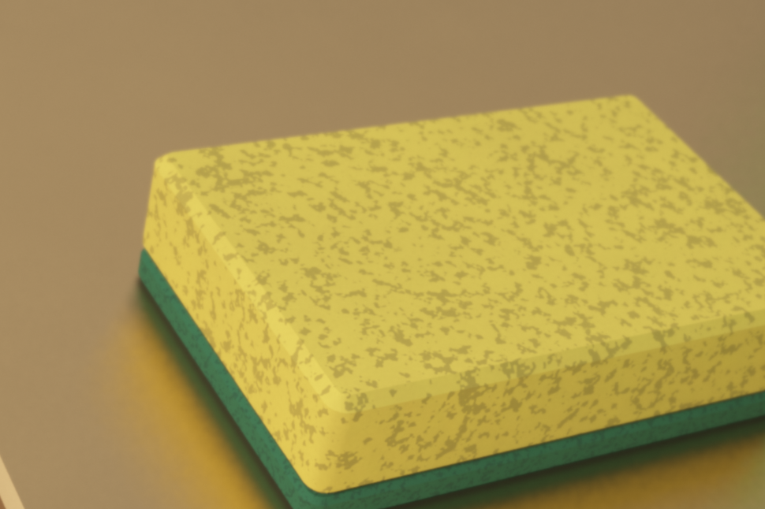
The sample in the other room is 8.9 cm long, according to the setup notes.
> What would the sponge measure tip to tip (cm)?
about 11.2 cm
